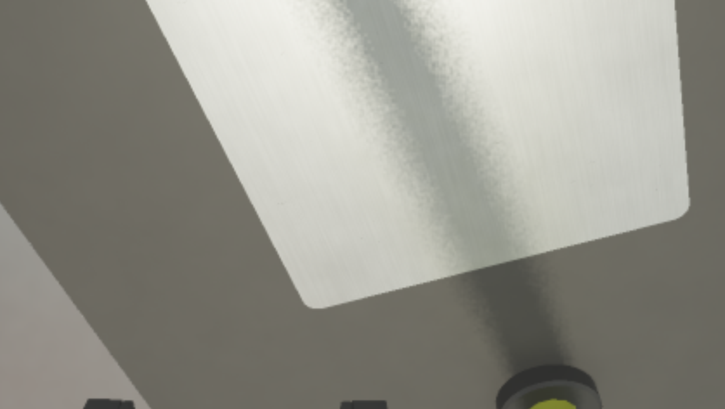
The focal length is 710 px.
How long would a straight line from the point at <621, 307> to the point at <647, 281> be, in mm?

32 mm

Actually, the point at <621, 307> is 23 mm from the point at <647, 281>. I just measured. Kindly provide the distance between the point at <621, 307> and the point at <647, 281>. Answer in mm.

23 mm

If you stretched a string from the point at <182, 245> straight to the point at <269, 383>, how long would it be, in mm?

121 mm

